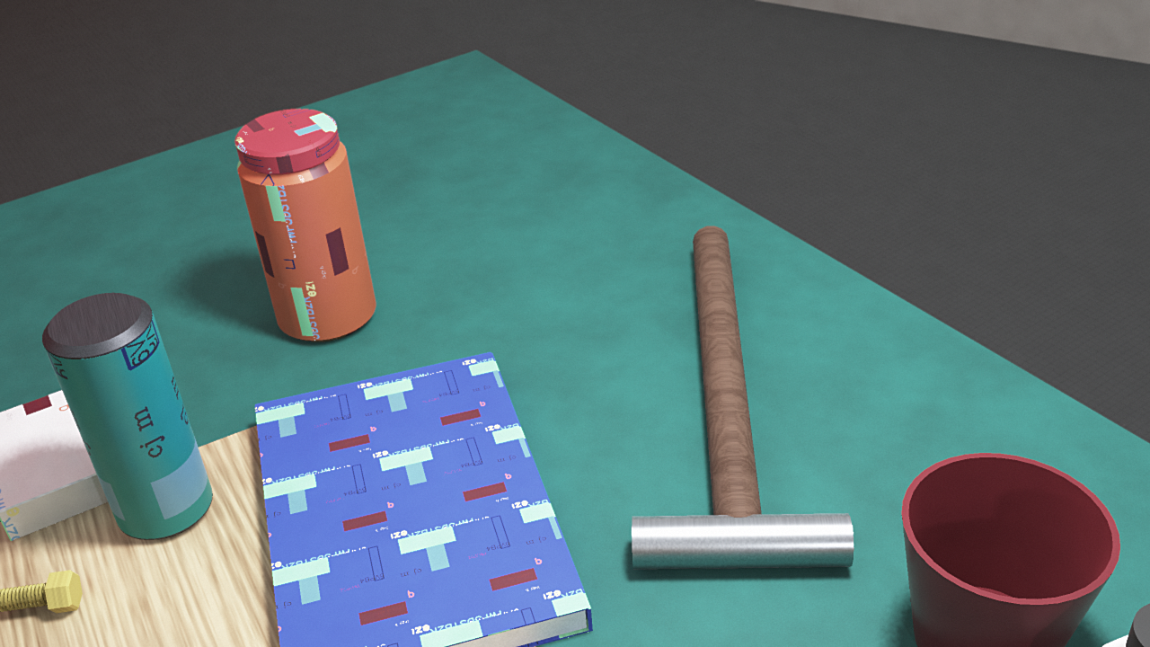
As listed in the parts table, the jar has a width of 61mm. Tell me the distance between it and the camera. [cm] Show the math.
True size ≈ 6.1 cm (given)
Edge pixels: (255, 238), (358, 212)
Apparent size = √((358 − 255)² + (238 − 212)²) = 106 px
Focal length ≈ 1170 px
Distance = focal length × true size / apparent size = 1170 × 6.1 / 106 = 67.3 cm
